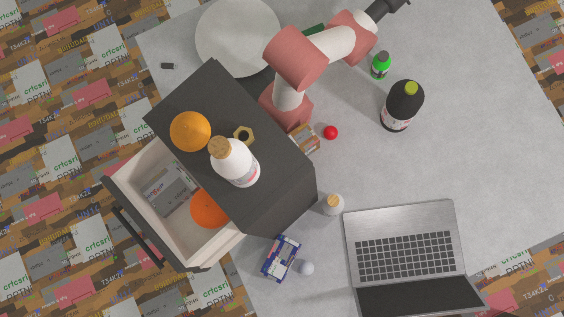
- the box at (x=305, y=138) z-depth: 150.7 centimetres
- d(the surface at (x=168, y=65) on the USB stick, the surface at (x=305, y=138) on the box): 49.8 centimetres
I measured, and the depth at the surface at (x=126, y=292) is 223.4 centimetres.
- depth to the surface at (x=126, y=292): 223.4 centimetres
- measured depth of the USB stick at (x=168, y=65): 168.4 centimetres
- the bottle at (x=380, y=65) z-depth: 152.8 centimetres
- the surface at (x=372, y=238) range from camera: 155.1 centimetres
